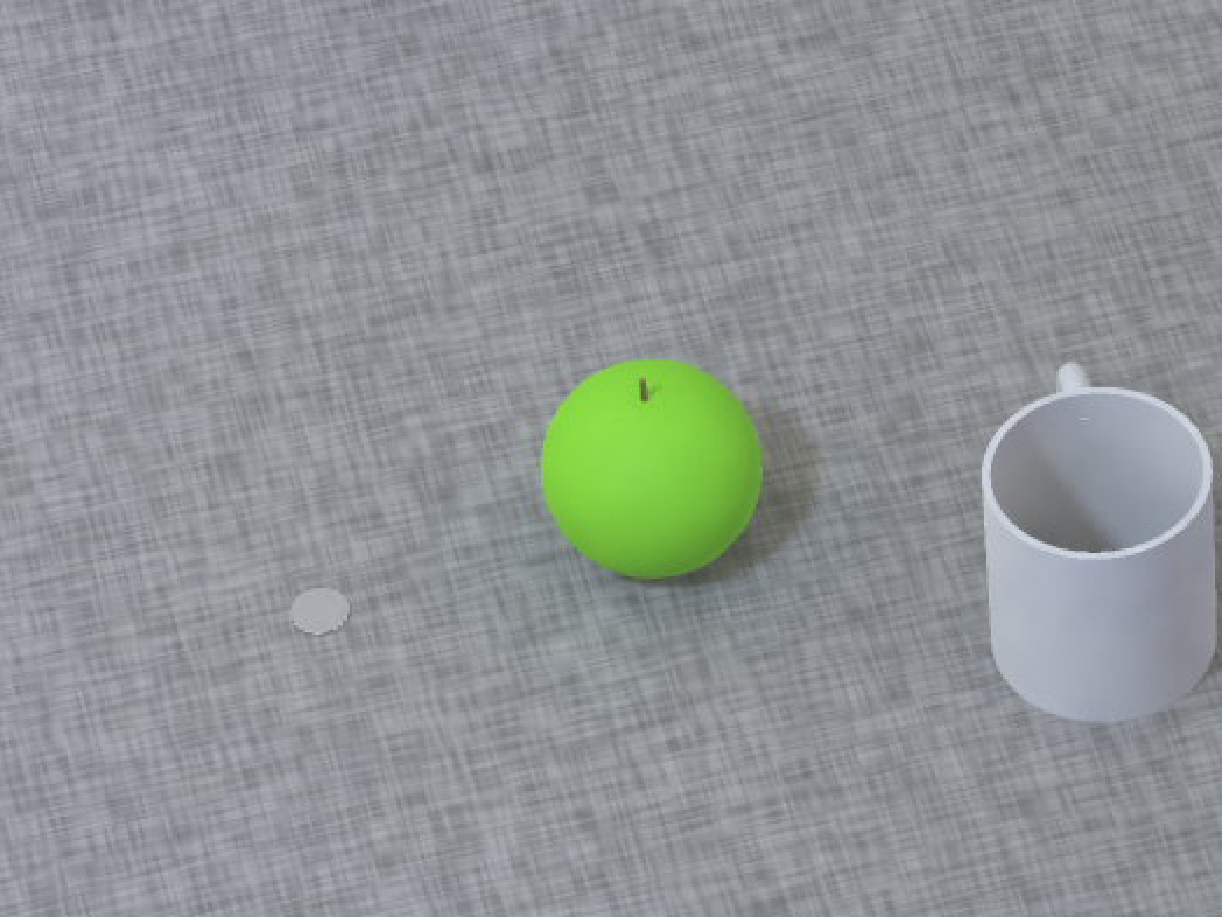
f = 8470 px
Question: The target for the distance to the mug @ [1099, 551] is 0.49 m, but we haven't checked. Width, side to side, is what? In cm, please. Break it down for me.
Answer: Distance ≈ 295.2 cm
Endpoints: (987, 547), (1213, 538)
Apparent size = √((1213 - 987)² + (547 - 538)²) = 226 px
True size = distance × apparent size / focal length = 295.2 × 226 / 8470 = 7.9 cm
